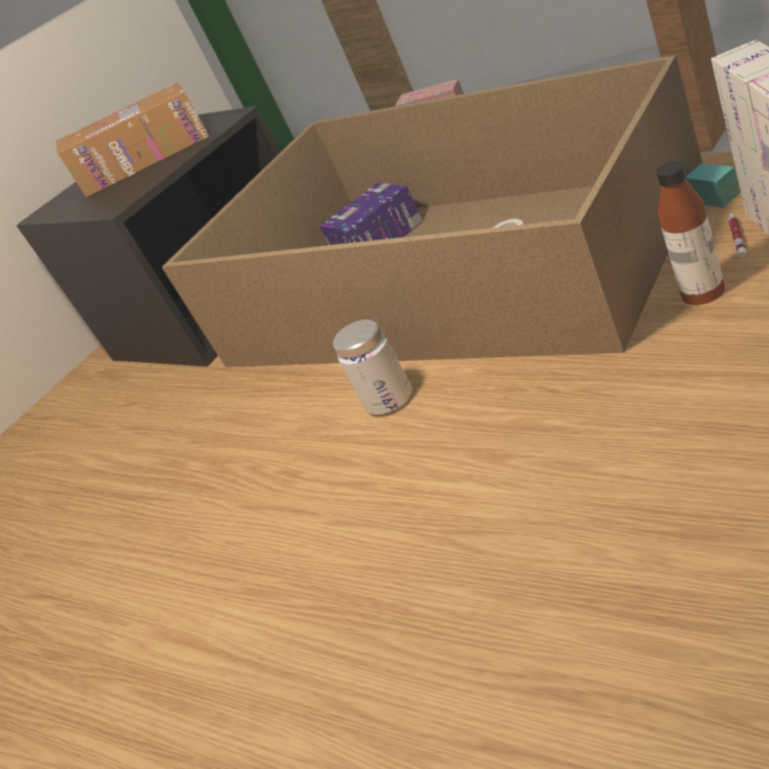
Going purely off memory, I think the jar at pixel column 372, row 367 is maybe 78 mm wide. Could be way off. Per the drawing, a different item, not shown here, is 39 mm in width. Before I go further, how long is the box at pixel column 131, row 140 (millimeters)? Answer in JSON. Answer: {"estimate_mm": 188}
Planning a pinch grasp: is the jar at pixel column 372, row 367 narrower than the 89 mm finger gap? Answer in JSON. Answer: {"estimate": true}
